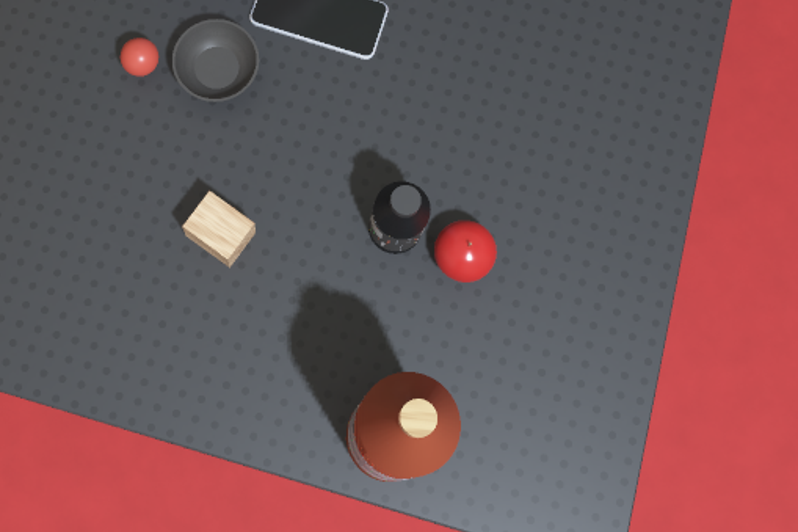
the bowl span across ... 9 cm
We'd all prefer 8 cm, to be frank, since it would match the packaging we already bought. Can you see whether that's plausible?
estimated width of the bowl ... 9 cm
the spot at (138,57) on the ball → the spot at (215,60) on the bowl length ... 9 cm
